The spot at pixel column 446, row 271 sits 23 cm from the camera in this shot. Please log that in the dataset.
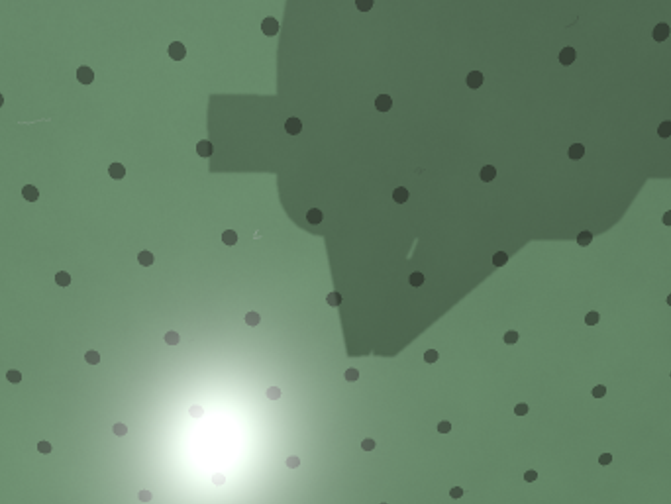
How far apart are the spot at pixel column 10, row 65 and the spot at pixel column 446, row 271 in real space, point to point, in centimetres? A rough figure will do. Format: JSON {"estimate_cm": 17}
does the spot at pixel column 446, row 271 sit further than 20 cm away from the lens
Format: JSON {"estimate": true}
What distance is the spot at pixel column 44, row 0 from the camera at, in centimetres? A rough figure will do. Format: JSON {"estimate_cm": 20}
